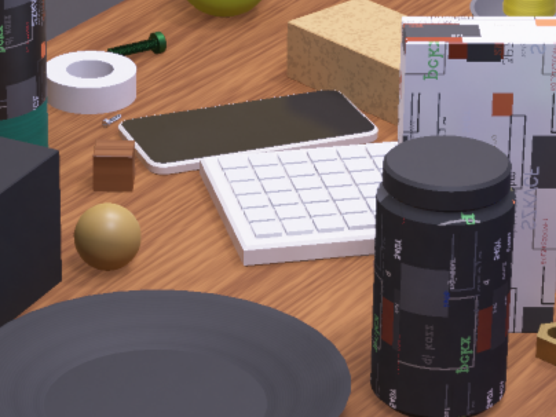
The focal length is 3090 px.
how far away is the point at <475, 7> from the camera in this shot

approx. 2.14 metres

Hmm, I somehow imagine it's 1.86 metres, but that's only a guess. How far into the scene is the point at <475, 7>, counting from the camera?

approx. 2.14 metres

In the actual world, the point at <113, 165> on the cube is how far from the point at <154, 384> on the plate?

approx. 0.26 metres

